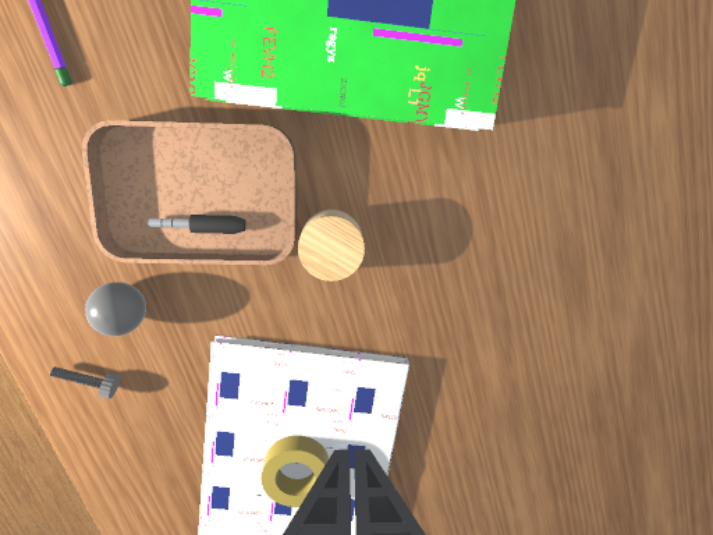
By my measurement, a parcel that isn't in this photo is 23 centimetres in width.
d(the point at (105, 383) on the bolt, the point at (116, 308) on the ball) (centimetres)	7.7
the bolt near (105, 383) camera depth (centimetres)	35.6
